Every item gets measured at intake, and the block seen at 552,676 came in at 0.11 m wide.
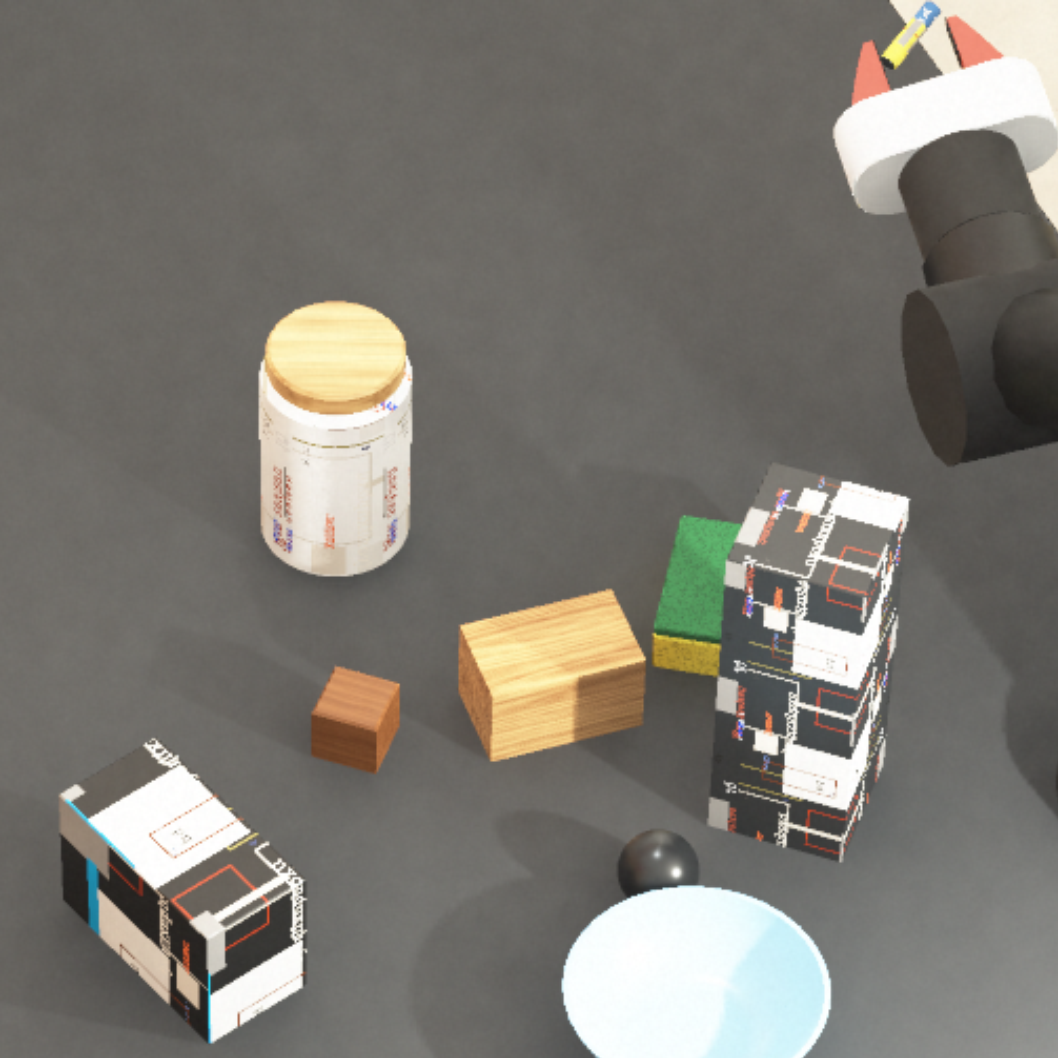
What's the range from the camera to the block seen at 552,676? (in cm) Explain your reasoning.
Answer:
Real span ≈ 11.0 cm (as stated)
Endpoints: (462, 696), (640, 653)
Apparent span = √((640 - 462)² + (696 - 653)²) = 183 px
Focal length ≈ 6550 px
Depth = focal length · real span / apparent span = 6550 · 11.0 / 183 = 393.7 cm
